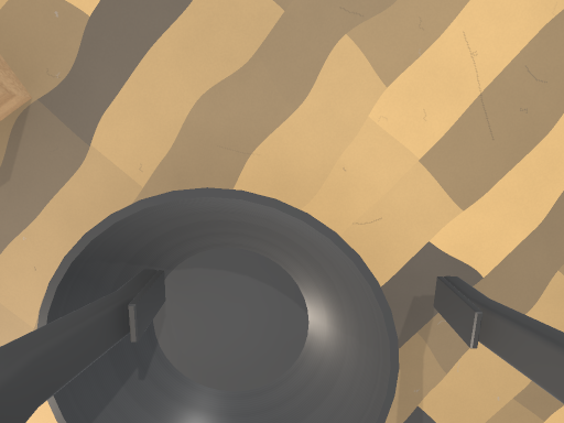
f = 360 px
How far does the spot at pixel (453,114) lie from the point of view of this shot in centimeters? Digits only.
14.4

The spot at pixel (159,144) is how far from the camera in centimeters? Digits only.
14.8

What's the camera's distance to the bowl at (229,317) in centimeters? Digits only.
15.8

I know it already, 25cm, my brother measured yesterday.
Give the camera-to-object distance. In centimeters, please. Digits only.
25

